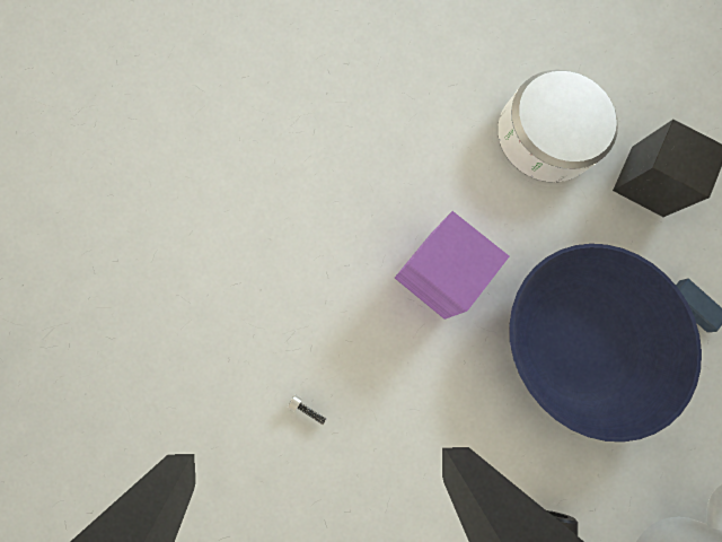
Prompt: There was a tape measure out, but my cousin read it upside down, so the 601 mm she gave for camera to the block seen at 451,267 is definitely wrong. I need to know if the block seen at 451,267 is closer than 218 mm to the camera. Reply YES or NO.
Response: NO.

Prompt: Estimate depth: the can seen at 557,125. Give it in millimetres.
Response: Depth: 384 mm.

